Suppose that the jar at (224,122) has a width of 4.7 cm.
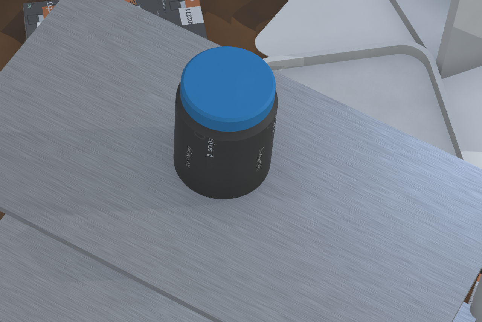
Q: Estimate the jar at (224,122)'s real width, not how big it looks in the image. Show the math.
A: Physical size ~ 4.7 cm (given)
There's nothing to calculate: the width is 4.7 cm.
